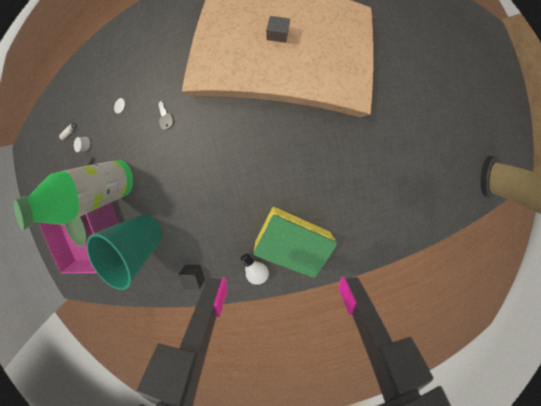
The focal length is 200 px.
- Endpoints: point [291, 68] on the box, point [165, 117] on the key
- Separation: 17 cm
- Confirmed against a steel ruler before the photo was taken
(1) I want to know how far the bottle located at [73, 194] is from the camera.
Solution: 13.2 cm
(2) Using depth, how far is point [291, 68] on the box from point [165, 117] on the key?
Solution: 17 cm
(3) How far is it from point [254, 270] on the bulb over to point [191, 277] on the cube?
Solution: 9.5 cm
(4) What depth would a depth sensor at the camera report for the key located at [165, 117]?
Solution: 21.7 cm
